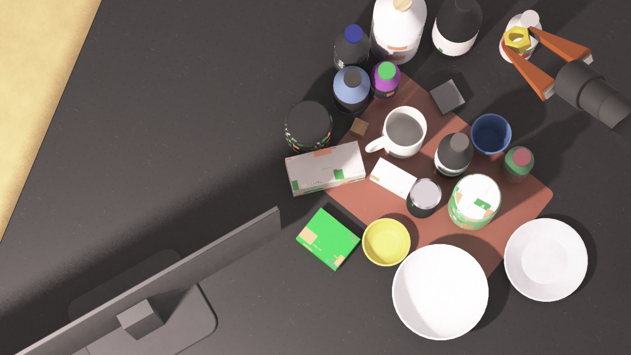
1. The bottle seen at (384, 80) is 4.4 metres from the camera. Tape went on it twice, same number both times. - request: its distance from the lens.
4.4 metres
